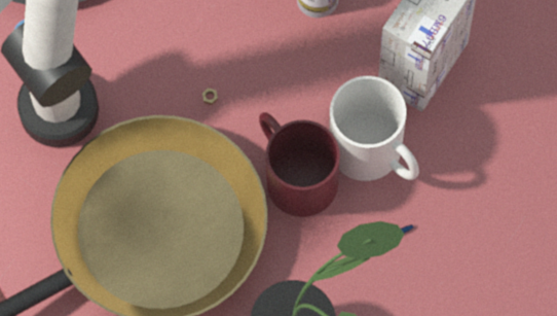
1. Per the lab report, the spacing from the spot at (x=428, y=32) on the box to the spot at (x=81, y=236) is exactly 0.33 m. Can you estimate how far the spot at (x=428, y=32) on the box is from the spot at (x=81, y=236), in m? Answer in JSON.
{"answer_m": 0.33}
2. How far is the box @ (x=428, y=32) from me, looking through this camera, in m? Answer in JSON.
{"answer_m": 1.93}
